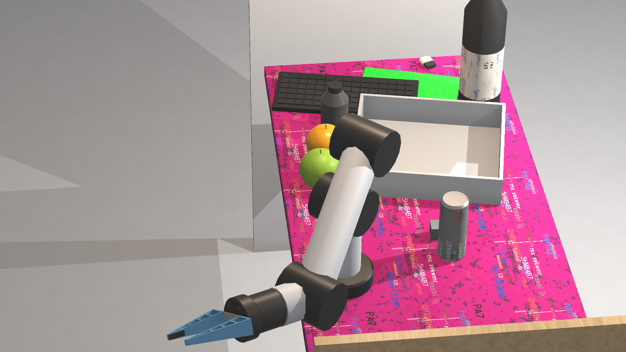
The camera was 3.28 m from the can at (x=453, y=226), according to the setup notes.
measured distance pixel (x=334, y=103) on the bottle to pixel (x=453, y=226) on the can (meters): 0.44
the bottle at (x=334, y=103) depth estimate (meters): 3.58
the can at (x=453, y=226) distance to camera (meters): 3.28
